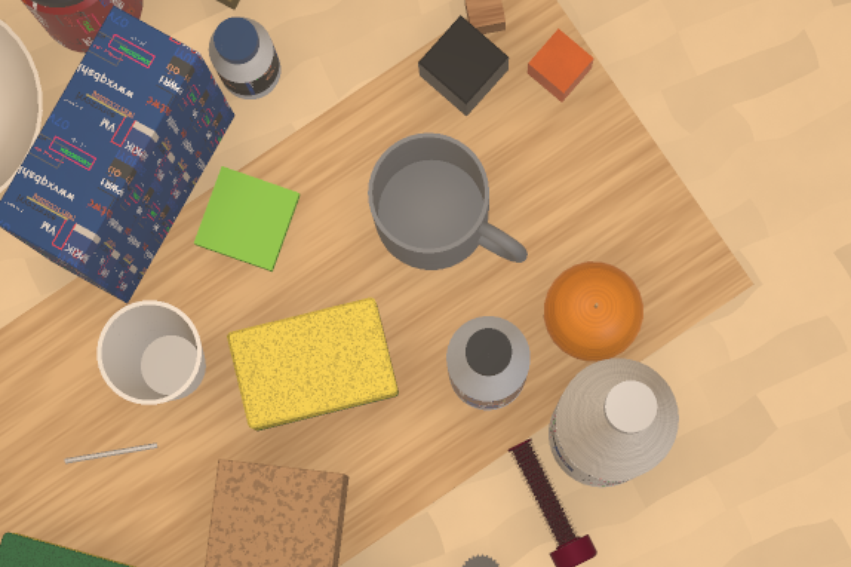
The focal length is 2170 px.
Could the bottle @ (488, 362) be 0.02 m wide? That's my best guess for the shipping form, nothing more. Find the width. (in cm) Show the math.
Depth ≈ 143.6 cm
Edge pixels: (446, 362), (530, 362)
Apparent size = 530 − 446 = 84 px
Actual size = depth × apparent size ÷ focal length = 143.6 × 84 ÷ 2170 = 5.6 cm
